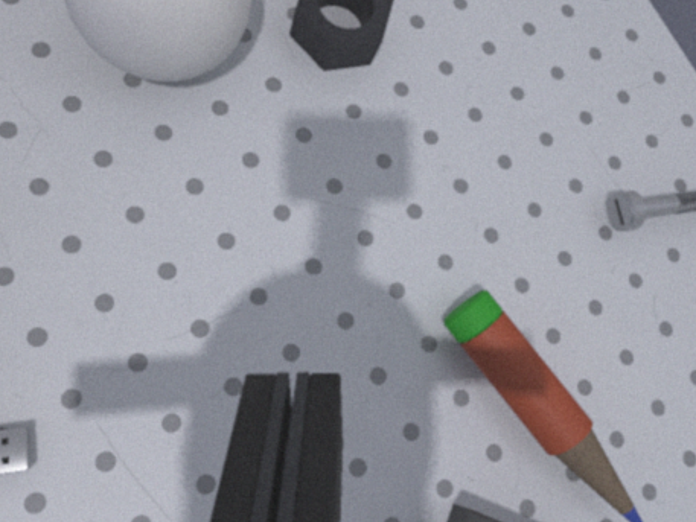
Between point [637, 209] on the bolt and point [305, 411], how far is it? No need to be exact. 20 centimeters
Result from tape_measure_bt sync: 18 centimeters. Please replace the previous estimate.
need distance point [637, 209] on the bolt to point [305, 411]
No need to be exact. 18 centimeters
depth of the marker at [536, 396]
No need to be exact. 19 centimeters
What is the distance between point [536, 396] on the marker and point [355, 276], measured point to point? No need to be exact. 7 centimeters
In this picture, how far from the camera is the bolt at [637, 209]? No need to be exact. 22 centimeters
